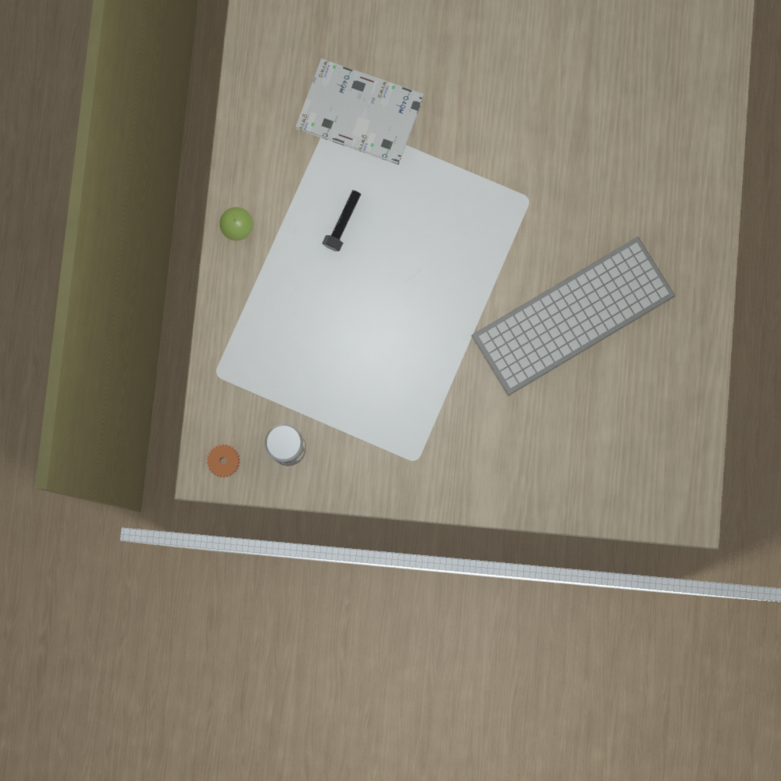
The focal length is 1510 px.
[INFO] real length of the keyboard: 0.36 m
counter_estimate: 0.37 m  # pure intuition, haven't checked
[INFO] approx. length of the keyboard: 0.36 m
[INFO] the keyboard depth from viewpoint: 2.75 m
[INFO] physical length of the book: 0.2 m
